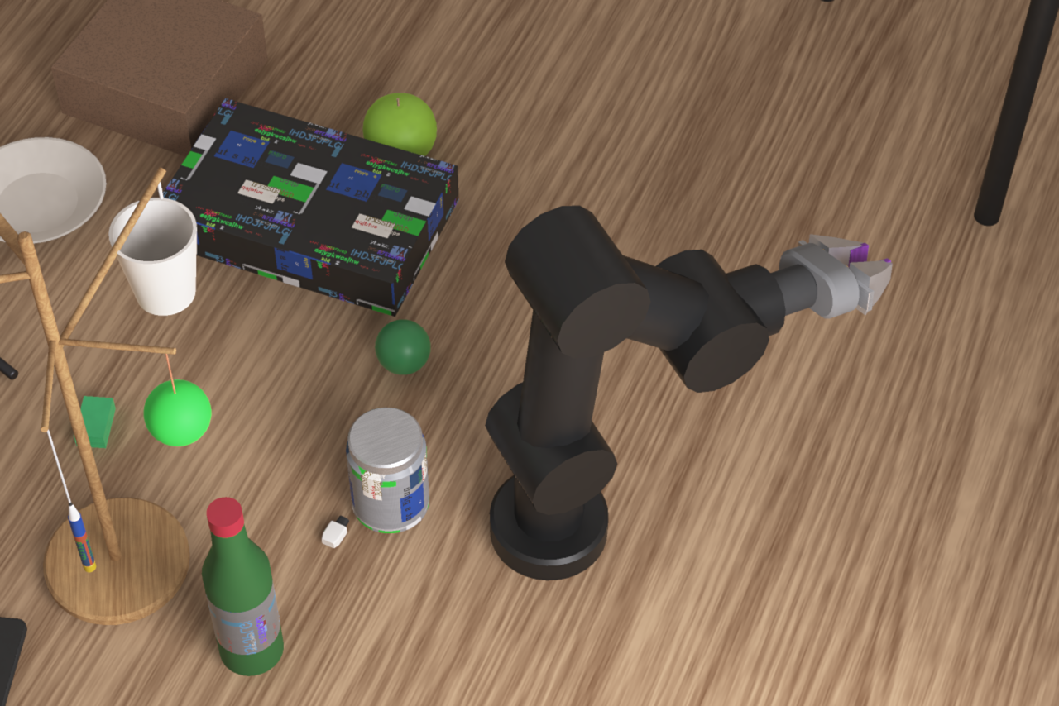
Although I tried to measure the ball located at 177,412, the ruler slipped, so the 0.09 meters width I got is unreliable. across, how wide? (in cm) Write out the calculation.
Depth ≈ 174.3 cm
Opposite edges: (147, 397), (207, 427)
Apparent size = √((207 - 147)² + (427 - 397)²) = 67 px
Focal length ≈ 2080 px
True size = depth · apparent size / focal length = 174.3 · 67 / 2080 = 5.6 cm
